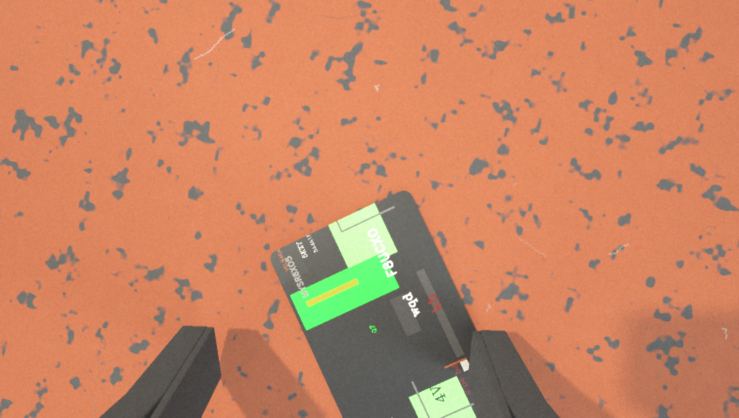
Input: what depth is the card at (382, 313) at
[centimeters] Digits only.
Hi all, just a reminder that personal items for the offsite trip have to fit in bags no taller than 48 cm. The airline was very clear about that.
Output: 14
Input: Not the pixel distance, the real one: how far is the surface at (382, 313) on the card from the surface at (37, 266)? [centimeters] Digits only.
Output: 12.6
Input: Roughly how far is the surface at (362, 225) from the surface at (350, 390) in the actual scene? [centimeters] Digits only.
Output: 5.7
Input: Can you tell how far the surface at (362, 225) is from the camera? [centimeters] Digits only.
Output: 14.1
